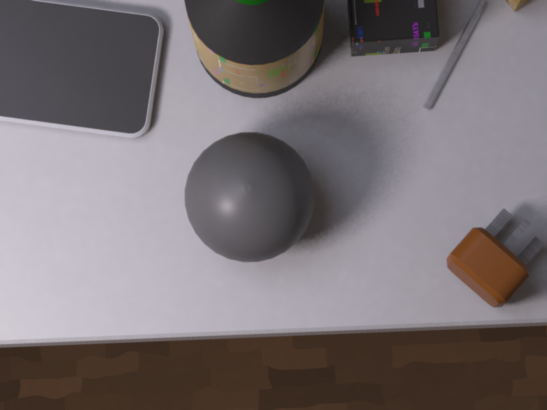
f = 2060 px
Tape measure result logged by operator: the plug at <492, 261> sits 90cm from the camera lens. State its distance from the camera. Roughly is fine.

90cm

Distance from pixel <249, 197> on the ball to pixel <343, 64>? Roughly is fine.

10cm

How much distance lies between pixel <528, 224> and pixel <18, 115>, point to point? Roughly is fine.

24cm

